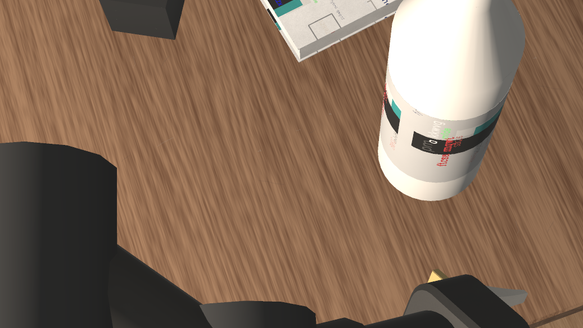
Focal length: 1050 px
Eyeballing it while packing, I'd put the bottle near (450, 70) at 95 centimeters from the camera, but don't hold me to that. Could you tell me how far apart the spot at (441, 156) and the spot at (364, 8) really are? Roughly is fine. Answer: 17 centimeters or so.
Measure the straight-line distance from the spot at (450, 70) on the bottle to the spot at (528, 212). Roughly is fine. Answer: Roughly 22 centimeters.
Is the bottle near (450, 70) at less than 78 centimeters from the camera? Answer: yes
